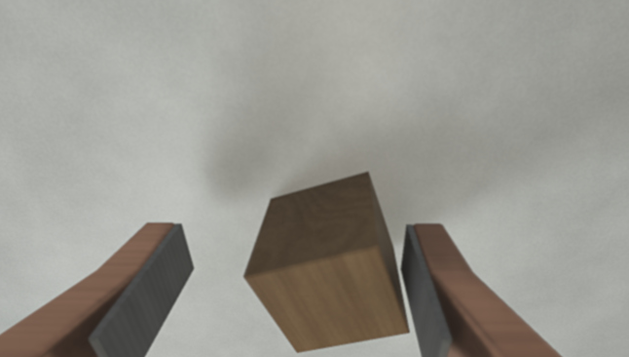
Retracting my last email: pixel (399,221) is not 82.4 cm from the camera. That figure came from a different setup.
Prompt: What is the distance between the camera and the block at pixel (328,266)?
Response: around 7.6 cm

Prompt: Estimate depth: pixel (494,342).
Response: around 5.6 cm

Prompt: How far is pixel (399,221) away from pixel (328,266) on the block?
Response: around 4.5 cm

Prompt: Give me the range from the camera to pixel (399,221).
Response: around 11.1 cm

